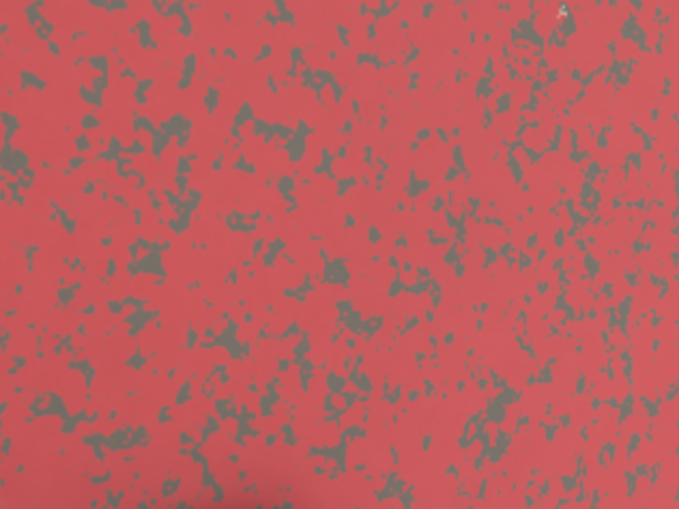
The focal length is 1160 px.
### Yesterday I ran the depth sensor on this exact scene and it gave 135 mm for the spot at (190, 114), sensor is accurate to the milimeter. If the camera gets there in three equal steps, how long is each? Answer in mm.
45 mm

